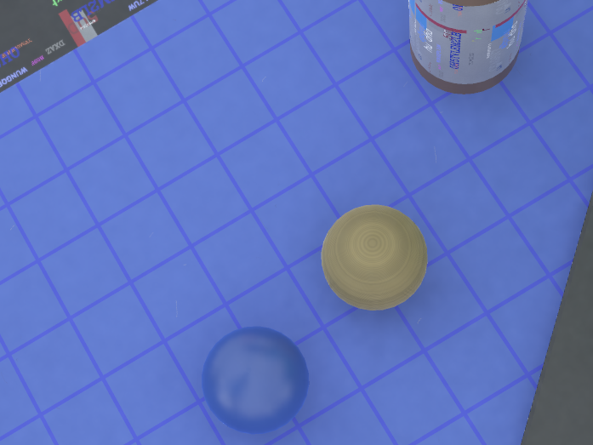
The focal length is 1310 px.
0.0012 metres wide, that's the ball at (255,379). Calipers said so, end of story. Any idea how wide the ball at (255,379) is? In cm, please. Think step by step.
0.0012 metres can't be right, so I'll go by the picture.
Distance from the camera: about 67.9 cm
Endpoints: (202, 379), (308, 379)
Size in pixels = 308 - 202 = 106 px
True size = distance from the camera * size in pixels / focal length = 67.9 * 106 / 1310 = 5.5 cm
